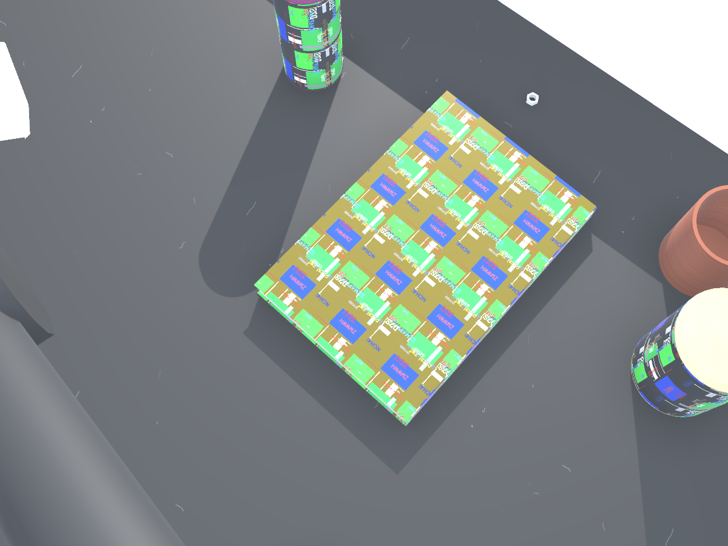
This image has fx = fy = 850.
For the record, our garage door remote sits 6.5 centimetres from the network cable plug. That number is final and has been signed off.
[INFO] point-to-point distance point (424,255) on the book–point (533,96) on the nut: 18.8 centimetres
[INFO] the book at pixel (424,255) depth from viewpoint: 69.1 centimetres
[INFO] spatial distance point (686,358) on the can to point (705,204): 15.7 centimetres
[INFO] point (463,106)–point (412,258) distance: 14.5 centimetres
